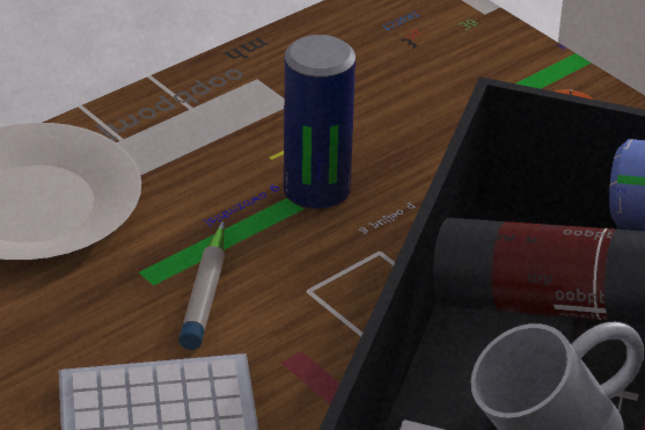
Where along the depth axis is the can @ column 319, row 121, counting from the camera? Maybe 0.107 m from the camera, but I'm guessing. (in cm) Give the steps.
Actual span ≈ 5.2 cm
Endpoints: (284, 122), (352, 122)
Apparent span = 352 - 284 = 68 px
Focal length ≈ 1870 px
Depth = focal length * actual span / apparent span = 1870 * 5.2 / 68 = 143.0 cm
